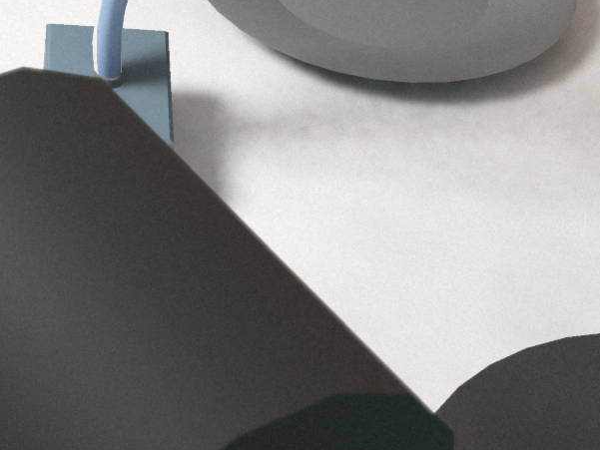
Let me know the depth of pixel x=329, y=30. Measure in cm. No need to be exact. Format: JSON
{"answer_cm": 112}
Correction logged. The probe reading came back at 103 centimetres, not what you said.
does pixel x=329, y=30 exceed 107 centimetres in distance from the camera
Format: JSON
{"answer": false}
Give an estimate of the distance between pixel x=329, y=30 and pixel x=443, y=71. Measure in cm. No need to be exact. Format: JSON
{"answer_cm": 6}
